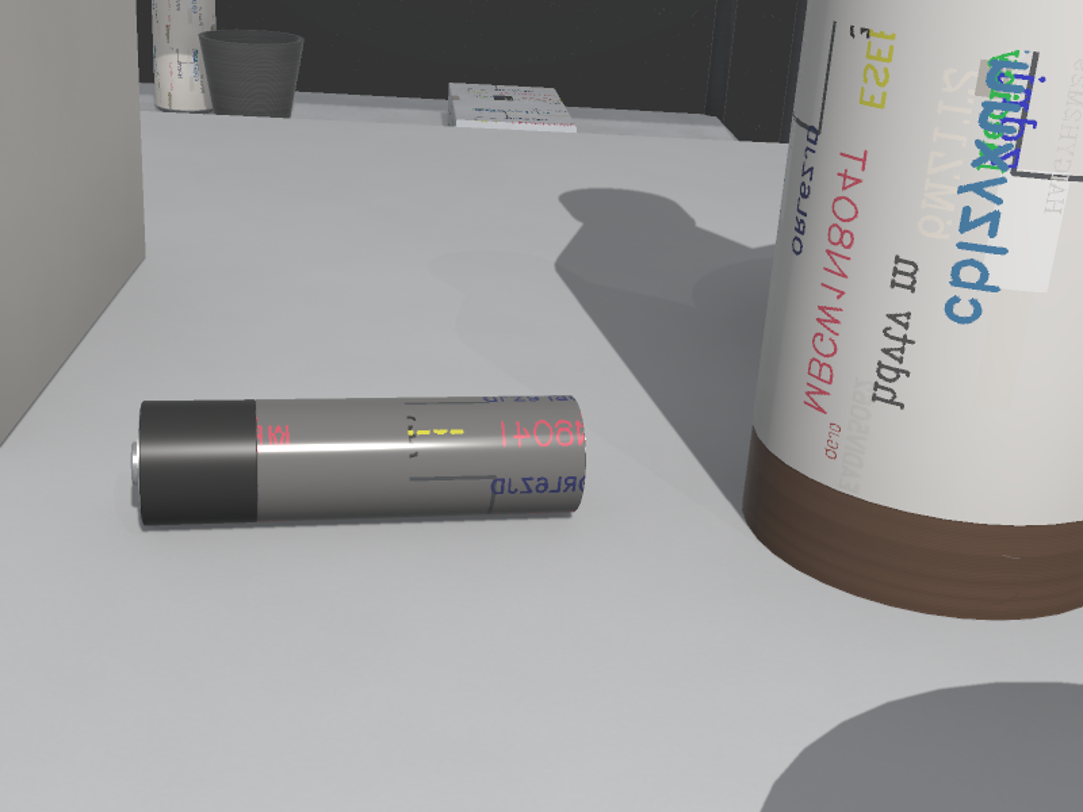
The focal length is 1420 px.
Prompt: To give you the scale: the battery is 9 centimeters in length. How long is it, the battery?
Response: 9 centimeters

